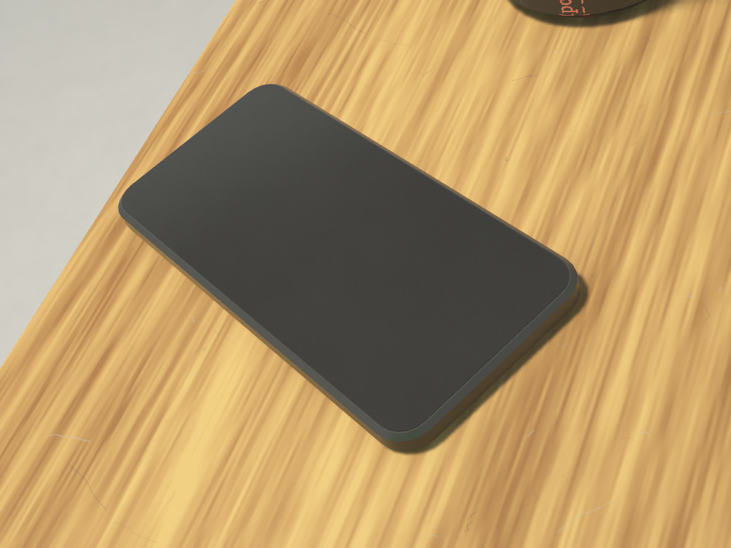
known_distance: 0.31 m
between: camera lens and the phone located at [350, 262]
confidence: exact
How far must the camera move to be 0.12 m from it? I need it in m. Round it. 0.19 m
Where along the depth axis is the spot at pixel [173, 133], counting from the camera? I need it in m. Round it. about 0.38 m
